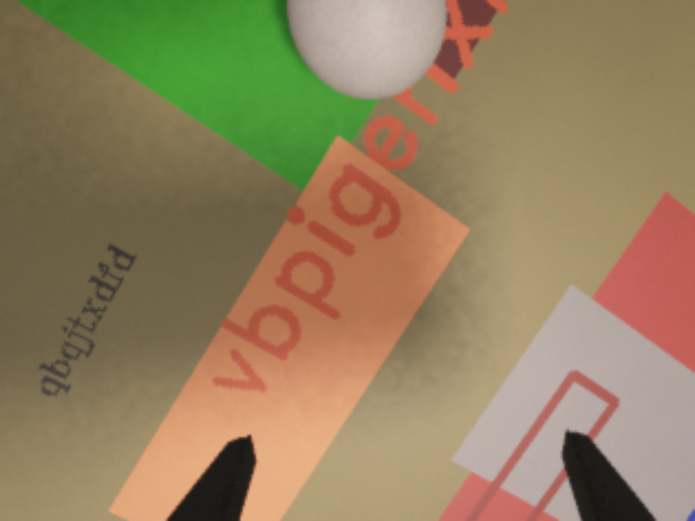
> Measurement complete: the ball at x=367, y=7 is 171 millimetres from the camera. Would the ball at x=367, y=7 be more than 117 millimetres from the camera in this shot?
Yes.
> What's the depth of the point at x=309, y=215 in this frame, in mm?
The point at x=309, y=215 is at a depth of 222 millimetres.
